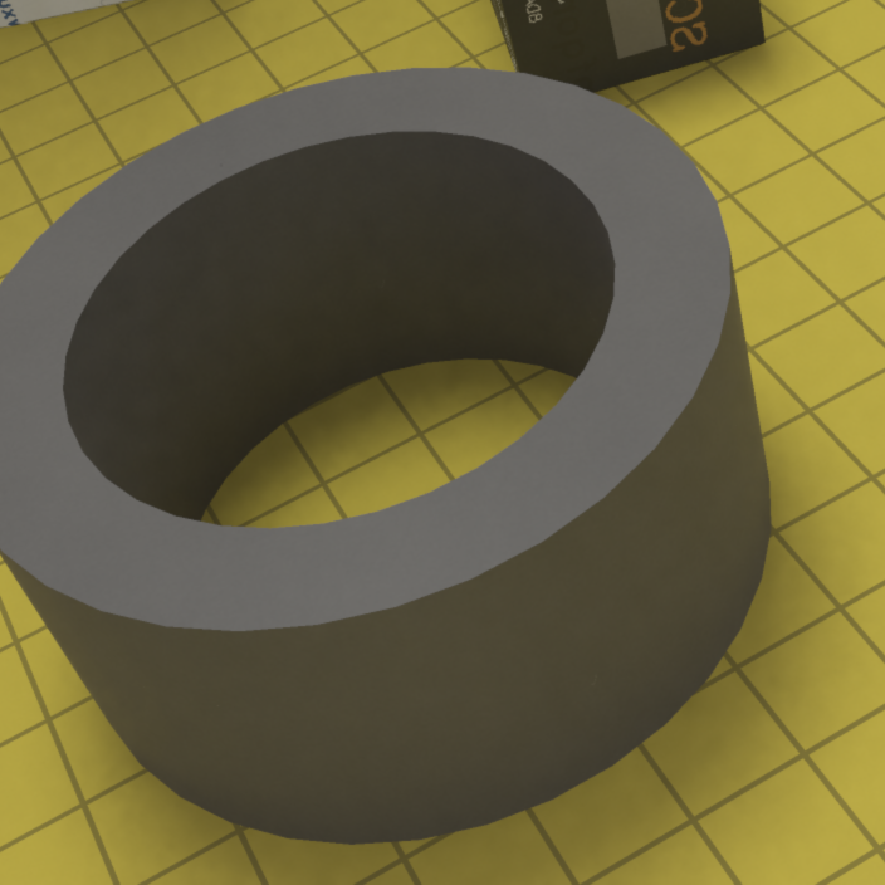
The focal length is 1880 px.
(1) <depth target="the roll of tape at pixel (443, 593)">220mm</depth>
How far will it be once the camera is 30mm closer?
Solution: 190mm
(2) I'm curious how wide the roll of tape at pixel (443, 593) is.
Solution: approximately 102mm
